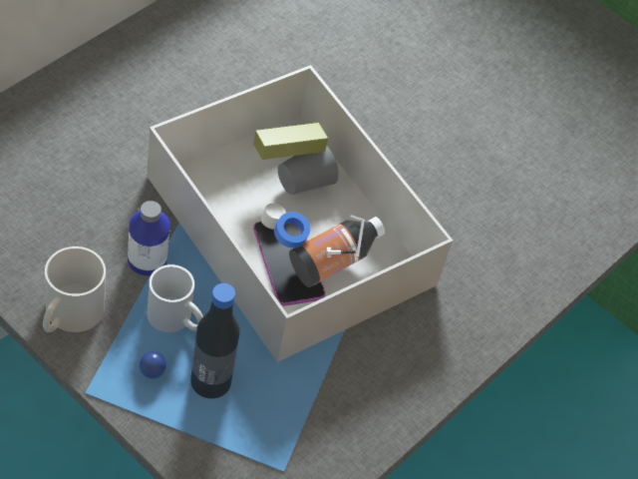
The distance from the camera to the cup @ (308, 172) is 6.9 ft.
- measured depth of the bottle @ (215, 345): 6 ft.
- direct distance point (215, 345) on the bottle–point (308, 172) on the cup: 1.3 ft.
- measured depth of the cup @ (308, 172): 6.9 ft.
